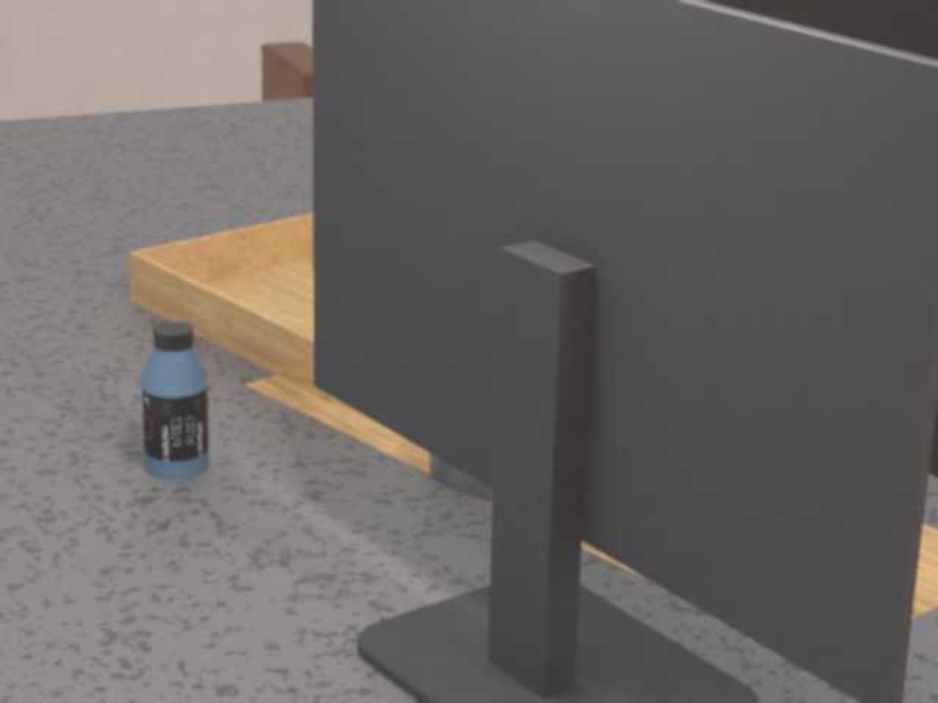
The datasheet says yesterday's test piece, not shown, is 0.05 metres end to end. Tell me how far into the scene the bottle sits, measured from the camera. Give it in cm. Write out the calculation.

True size ~ 11.9 cm
Edges: (172, 321), (177, 479)
Size in pixels = sqrt((177 - 172)**2 + (479 - 321)**2) = 158 px
Focal length ~ 2030 px
Depth = focal length * true size / size in pixels = 2030 * 11.9 / 158 = 152.9 cm
